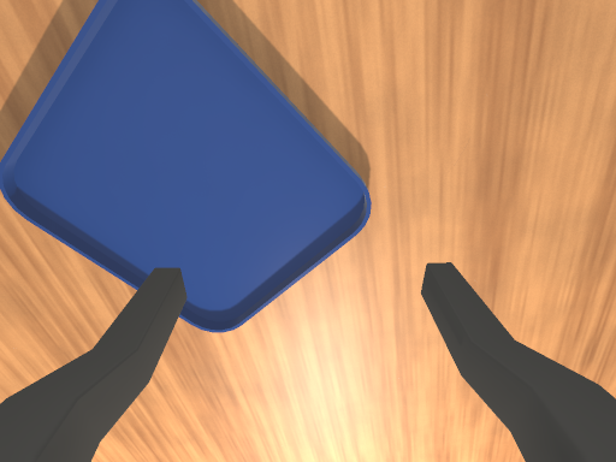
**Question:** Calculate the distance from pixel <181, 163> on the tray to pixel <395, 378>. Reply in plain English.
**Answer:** About 23.1 centimeters, straight-line.

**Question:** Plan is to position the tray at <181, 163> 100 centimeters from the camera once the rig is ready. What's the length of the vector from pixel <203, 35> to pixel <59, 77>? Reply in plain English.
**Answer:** 6.9 centimeters or so.

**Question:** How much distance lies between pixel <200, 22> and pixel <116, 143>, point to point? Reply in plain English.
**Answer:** Roughly 7.5 centimeters in a straight line.

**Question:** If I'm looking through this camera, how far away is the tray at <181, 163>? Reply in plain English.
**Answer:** Close to 18.1 centimeters.

